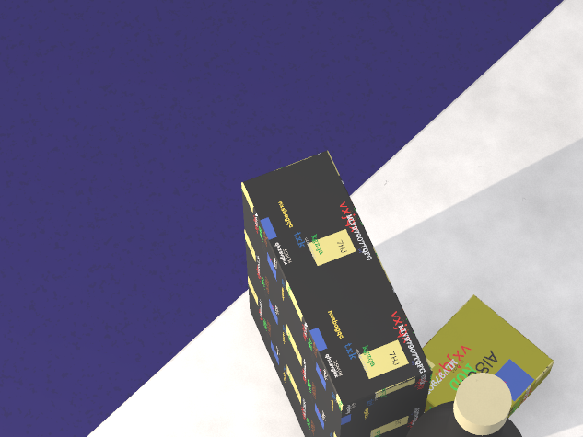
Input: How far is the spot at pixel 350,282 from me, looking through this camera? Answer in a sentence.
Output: The depth of the spot at pixel 350,282 is 41.9 in.
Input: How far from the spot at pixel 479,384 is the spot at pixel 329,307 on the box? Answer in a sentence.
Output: The spot at pixel 329,307 on the box and the spot at pixel 479,384 are 5.4 in apart.
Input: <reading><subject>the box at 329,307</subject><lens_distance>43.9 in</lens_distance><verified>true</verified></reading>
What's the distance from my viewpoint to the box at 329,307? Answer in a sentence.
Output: The depth at the box at 329,307 is 43.9 in.
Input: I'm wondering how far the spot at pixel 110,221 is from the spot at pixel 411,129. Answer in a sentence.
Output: The distance from the spot at pixel 411,129 to the spot at pixel 110,221 is 15.5 in.
